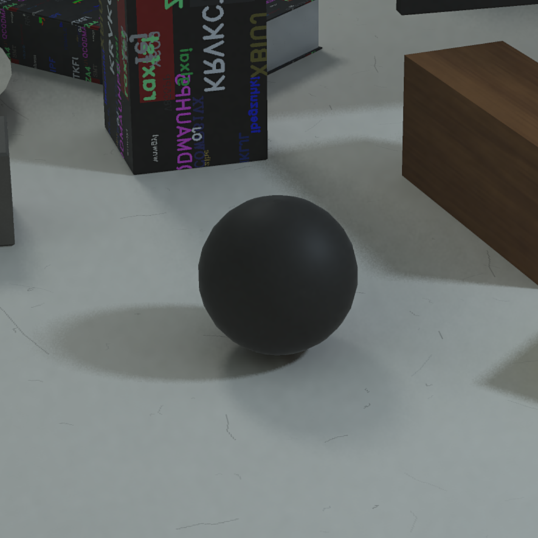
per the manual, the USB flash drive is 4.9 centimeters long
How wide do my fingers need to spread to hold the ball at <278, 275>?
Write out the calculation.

Distance: about 81.7 cm
Edge pixels: (198, 275), (357, 275)
Size in the image = 357 - 198 = 159 px
Focal length: about 1990 px
Real size = distance * size in the image / focal length = 81.7 * 159 / 1990 = 6.5 cm
